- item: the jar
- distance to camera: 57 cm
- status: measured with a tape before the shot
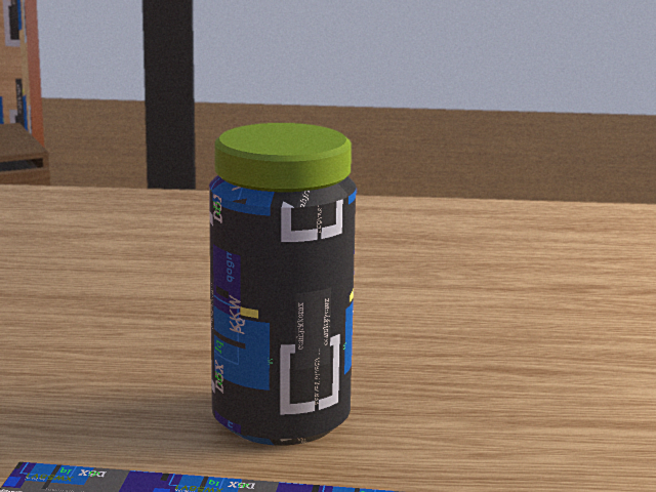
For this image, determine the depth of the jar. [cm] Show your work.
Distance from the camera: about 57.0 cm (your figure)
Answer: 57.0 cm
